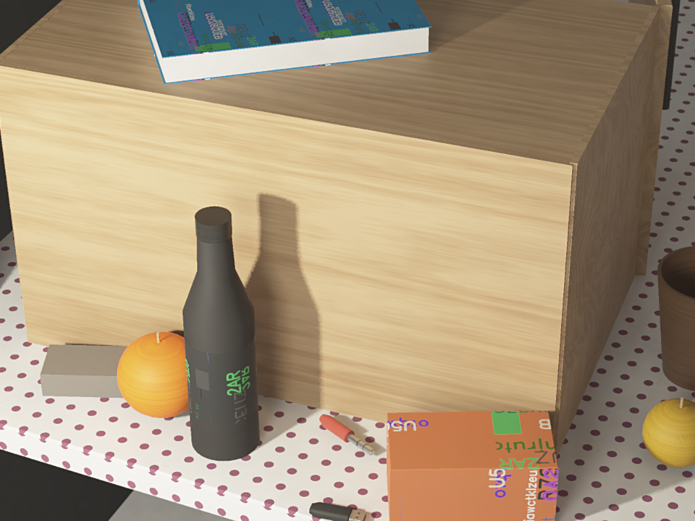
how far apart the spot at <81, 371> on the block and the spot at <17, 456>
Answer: 2.7 feet.
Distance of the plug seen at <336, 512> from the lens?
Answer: 4.9 feet.
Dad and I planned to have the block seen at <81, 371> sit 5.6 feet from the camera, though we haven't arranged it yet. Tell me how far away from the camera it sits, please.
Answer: 5.4 feet.
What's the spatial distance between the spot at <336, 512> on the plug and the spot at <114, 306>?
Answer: 1 foot.
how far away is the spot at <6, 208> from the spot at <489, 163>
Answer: 3.2 feet.
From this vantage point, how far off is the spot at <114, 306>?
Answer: 5.4 feet.
